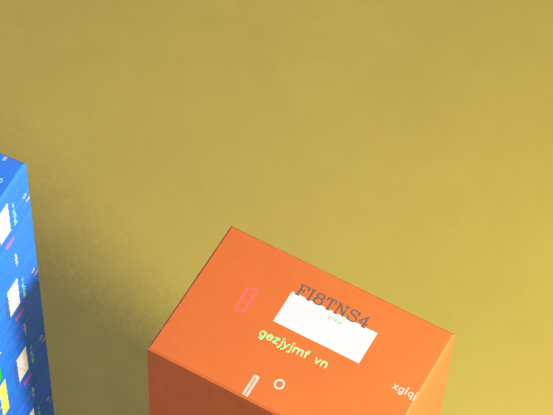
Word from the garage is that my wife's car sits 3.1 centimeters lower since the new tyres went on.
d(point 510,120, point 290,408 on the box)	31.8 centimeters
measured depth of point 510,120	106.2 centimeters
